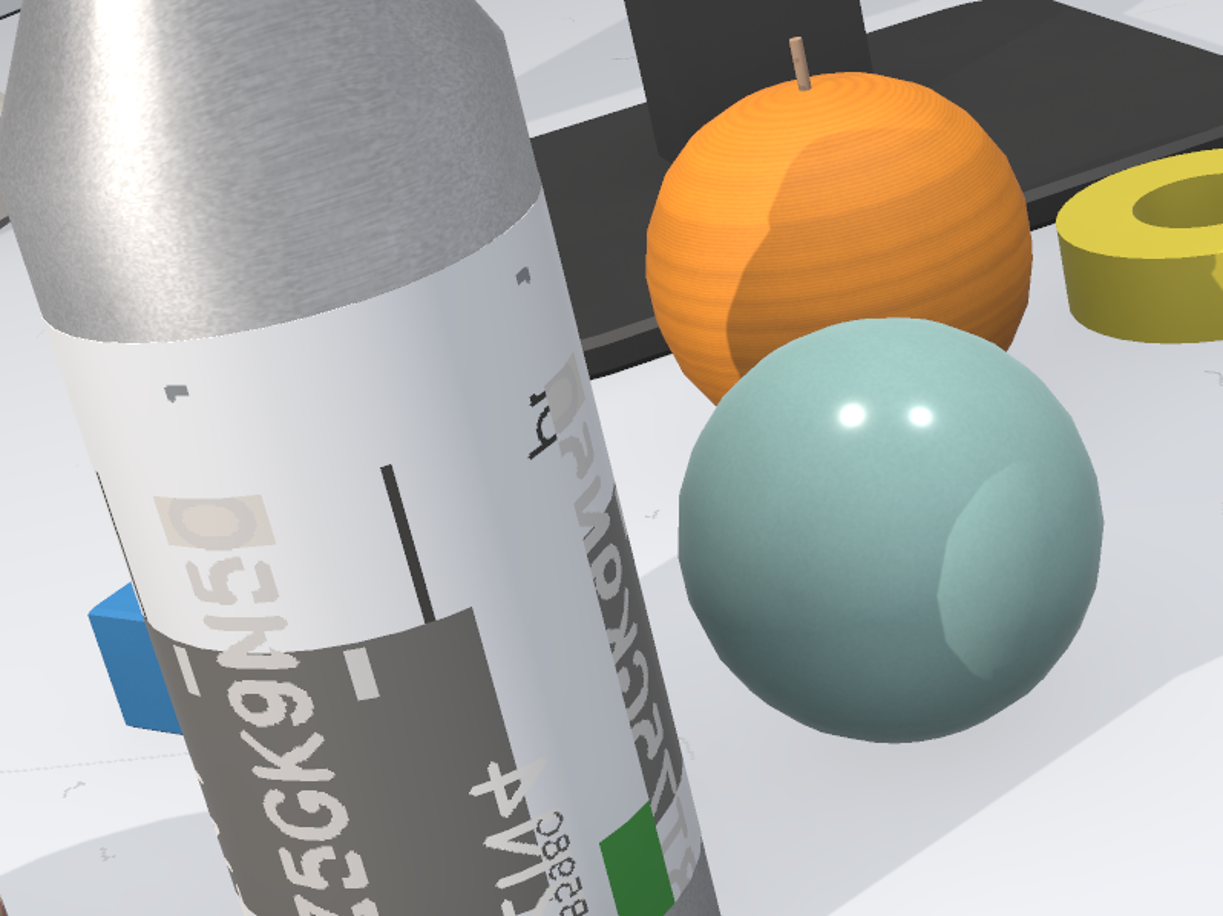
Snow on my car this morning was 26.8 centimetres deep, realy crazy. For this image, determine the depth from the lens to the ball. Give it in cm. About 37.6 centimetres.
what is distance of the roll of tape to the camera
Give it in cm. About 52.6 centimetres.
